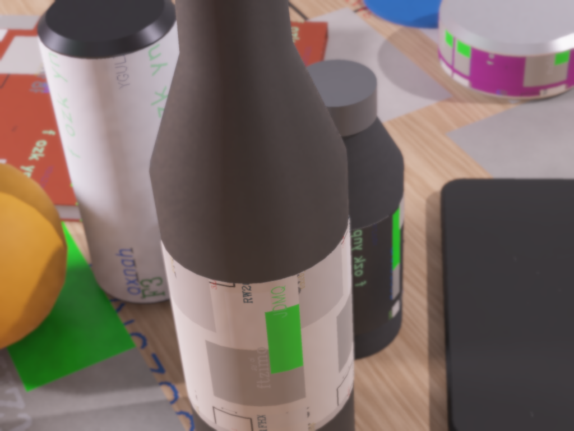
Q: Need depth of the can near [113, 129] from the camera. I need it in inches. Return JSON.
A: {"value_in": 16.5}
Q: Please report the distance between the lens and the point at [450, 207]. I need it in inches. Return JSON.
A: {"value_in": 20.1}
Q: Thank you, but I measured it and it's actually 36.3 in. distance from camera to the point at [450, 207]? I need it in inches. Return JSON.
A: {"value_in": 36.3}
